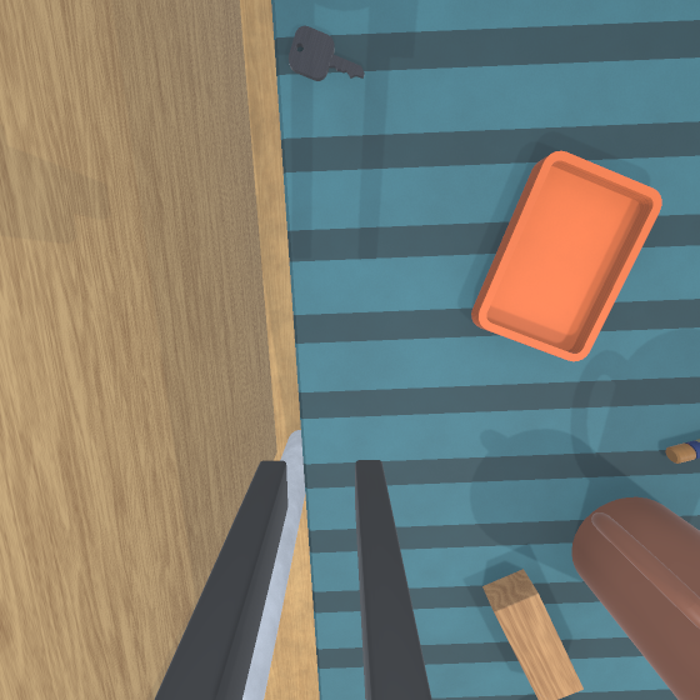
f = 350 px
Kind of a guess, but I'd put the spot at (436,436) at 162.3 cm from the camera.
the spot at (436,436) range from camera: 22.6 cm
